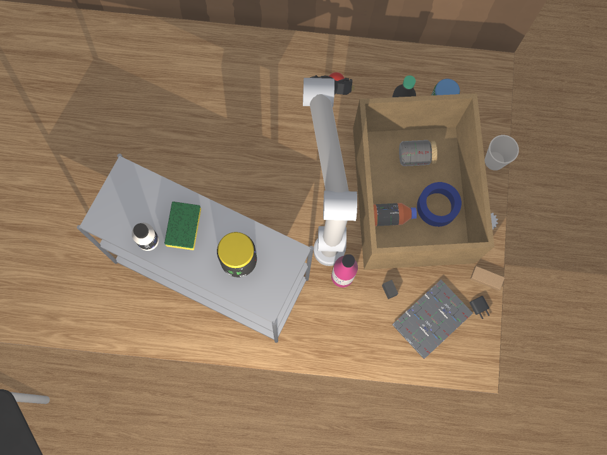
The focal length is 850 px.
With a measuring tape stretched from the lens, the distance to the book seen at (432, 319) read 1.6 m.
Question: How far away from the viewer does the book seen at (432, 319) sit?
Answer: 1.6 m

